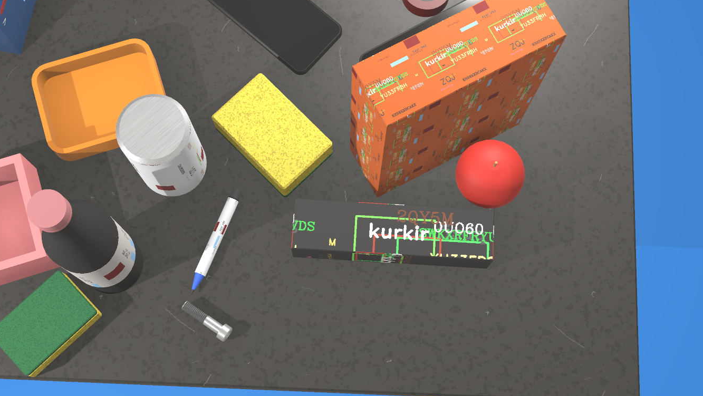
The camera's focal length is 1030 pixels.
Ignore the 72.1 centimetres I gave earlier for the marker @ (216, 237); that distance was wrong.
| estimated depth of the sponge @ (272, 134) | 99.8 centimetres |
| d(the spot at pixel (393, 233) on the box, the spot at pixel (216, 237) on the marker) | 17.3 centimetres |
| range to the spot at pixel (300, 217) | 96.8 centimetres |
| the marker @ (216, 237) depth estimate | 99.8 centimetres |
